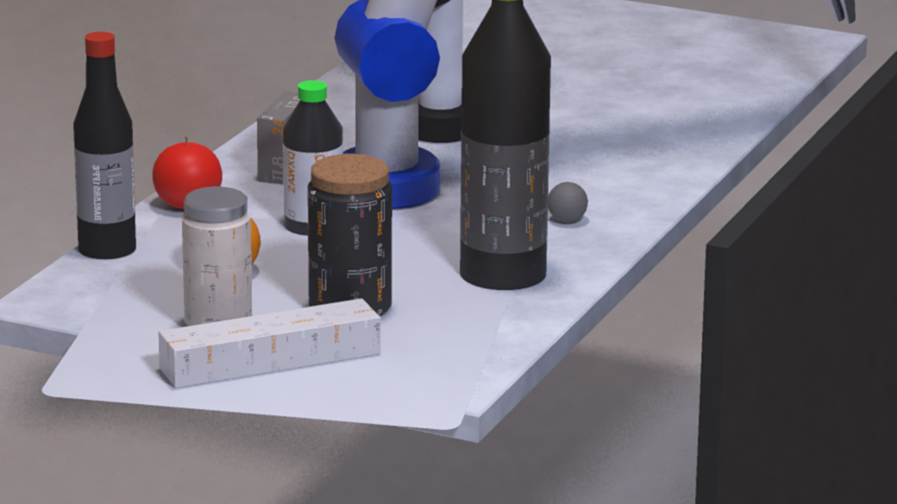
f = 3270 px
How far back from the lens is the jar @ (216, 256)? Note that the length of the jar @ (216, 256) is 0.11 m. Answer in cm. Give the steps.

True size ≈ 11.0 cm, as given
Endpoints: (215, 187), (218, 320)
Size in pixels = √((218 - 215)² + (320 - 187)²) = 133 px
Depth = focal length × true size / size in pixels = 3270 × 11.0 / 133 = 270.5 cm
